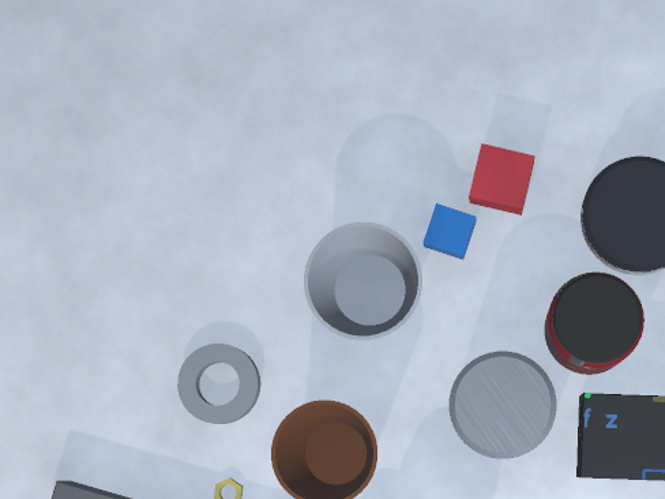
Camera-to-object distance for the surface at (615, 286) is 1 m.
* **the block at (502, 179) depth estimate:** 1.1 m
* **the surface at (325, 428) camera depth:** 1.1 m
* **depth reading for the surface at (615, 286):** 1 m
